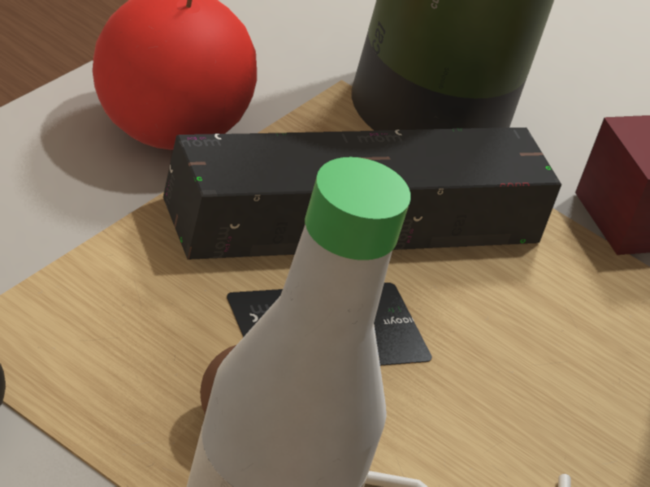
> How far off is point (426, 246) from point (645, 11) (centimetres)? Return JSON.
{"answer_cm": 30.6}
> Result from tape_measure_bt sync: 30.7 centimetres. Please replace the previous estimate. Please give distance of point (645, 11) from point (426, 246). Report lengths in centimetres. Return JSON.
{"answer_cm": 30.7}
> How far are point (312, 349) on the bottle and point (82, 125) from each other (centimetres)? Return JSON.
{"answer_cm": 38.5}
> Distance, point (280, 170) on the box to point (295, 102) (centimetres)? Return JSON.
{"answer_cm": 12.4}
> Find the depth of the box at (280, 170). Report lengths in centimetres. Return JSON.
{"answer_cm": 92.7}
